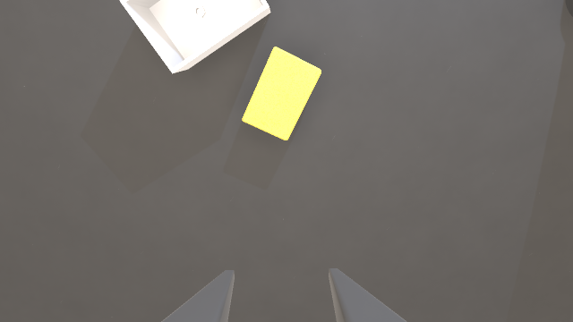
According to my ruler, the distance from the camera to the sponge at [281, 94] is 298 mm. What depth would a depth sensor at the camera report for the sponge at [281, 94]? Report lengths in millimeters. 298 mm
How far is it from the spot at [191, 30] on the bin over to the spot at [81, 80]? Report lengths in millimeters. Approximately 120 mm
